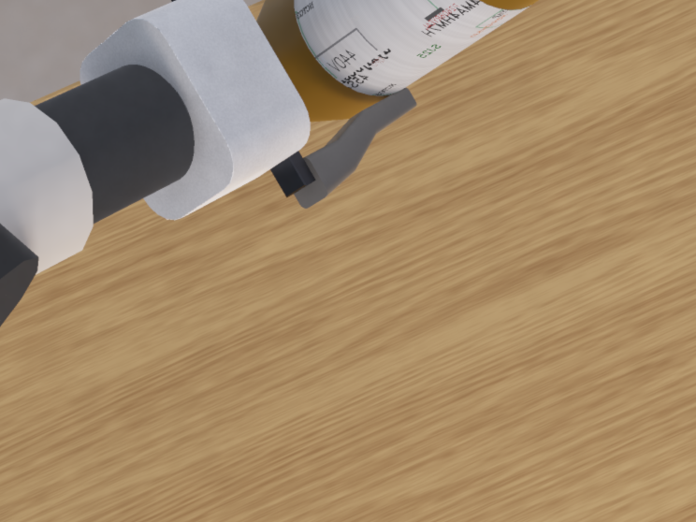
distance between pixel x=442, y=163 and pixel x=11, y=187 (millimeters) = 366
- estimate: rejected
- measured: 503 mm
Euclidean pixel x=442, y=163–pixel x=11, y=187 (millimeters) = 503
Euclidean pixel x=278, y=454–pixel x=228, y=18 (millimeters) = 407
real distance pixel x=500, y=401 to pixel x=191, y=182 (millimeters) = 401
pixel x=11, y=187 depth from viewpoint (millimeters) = 800
